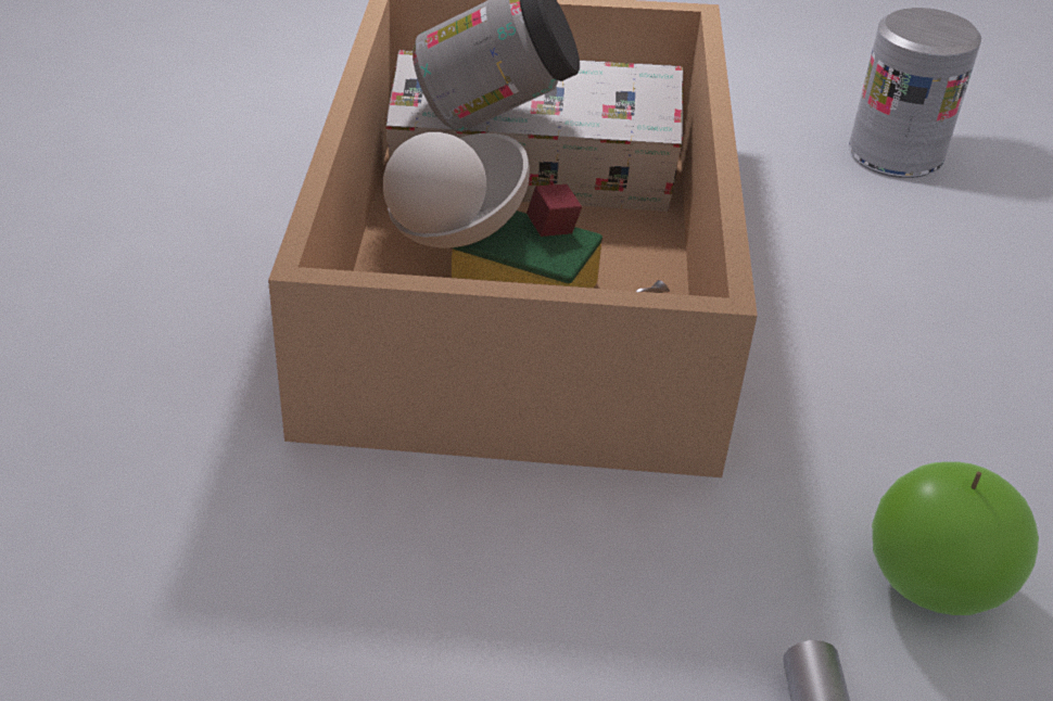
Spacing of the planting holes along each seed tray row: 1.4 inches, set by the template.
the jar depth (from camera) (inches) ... 32.6
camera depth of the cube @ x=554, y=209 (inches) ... 32.6
